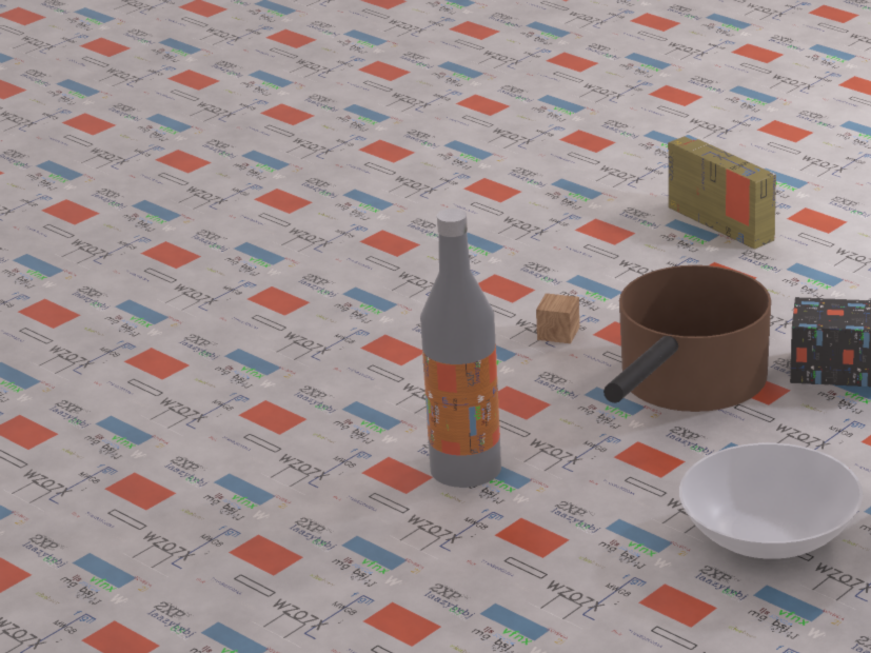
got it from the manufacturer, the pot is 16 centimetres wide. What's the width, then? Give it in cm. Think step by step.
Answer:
Actual size ≈ 16.0 cm (given)
Answer: 16.0 cm
